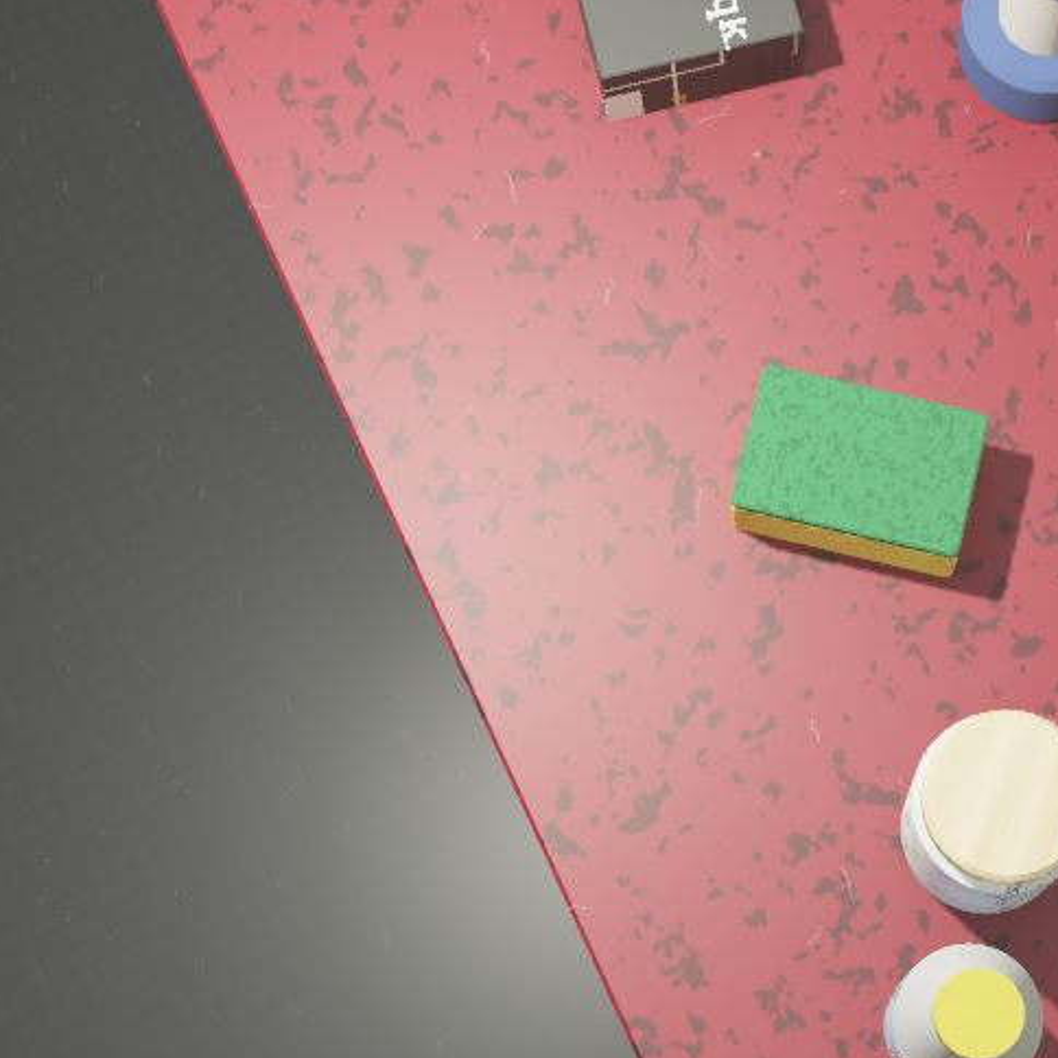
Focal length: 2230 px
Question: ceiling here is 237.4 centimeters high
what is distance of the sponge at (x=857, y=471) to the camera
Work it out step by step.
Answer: Real span ≈ 9.2 cm
Opposite edges: (745, 444), (970, 497)
Span in the image = √((970 - 745)² + (497 - 444)²) = 231 px
Depth = focal length × real span / span in the image = 2230 × 9.2 / 231 = 88.8 cm
